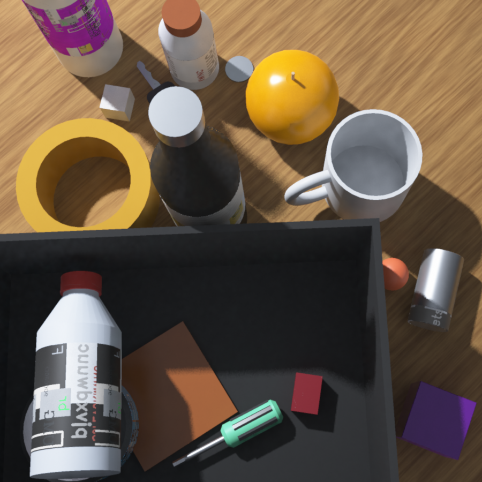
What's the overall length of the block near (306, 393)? 30 millimeters or so.
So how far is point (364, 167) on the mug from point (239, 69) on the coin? 144 millimeters
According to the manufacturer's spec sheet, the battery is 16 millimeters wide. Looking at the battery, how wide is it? 16 millimeters
